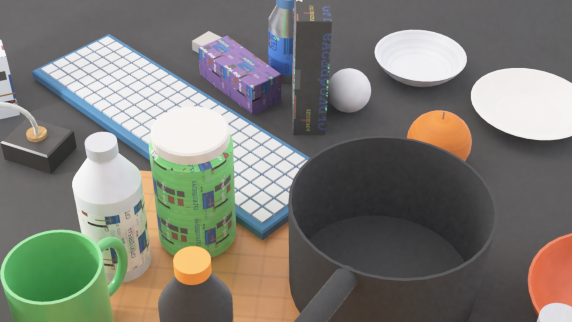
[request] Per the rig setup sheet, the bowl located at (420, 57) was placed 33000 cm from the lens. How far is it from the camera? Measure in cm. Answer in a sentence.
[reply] 33000 cm can't be right. It looks like about 121.7 cm.
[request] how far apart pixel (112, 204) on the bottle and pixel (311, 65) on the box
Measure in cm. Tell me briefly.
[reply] Approximately 31.5 cm.
